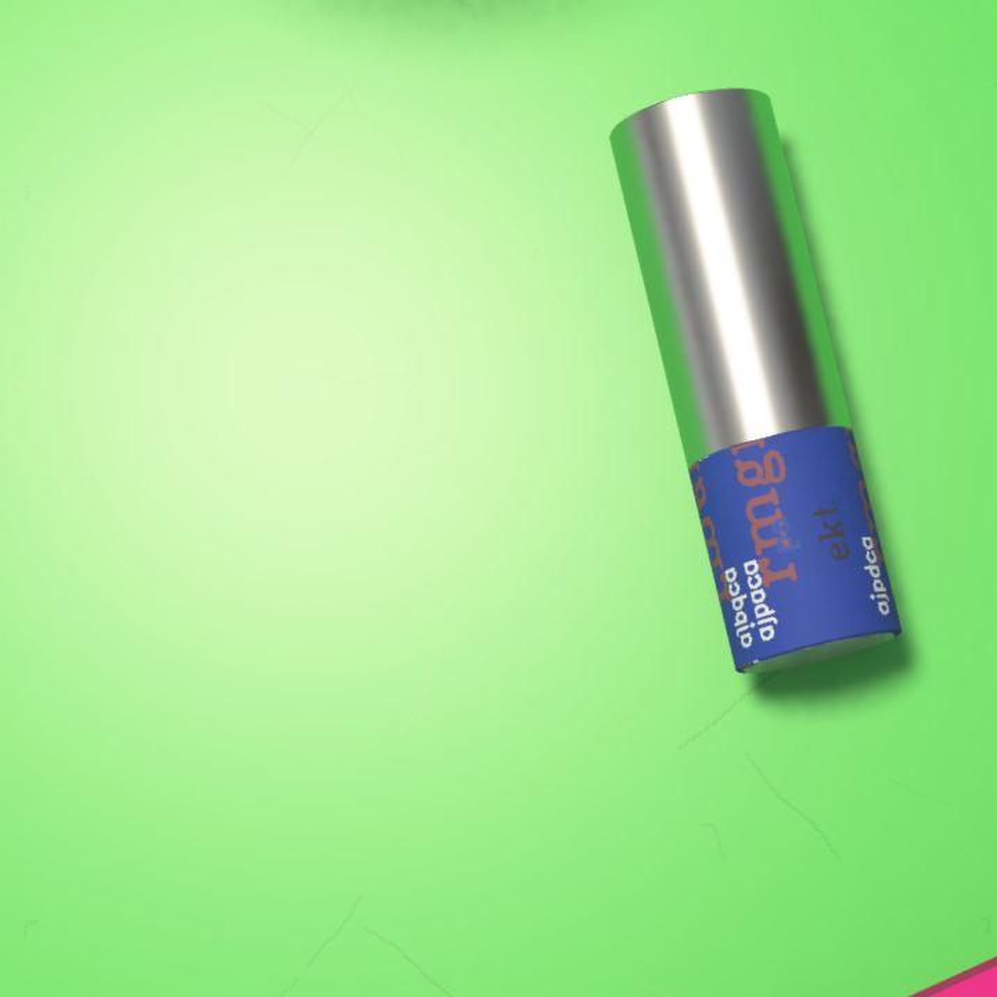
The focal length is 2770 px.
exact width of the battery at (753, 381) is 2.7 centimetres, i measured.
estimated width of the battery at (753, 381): 2.7 centimetres.
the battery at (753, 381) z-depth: 44.4 centimetres.
